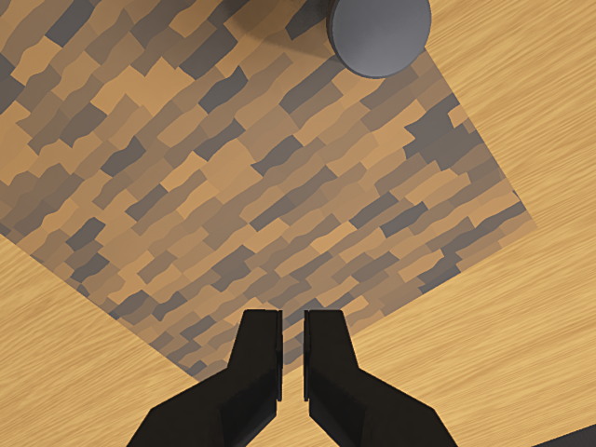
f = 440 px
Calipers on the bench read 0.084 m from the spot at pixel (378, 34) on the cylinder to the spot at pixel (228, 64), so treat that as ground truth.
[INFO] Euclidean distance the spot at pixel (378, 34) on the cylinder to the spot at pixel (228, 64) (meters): 0.084
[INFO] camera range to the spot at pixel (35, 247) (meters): 0.299
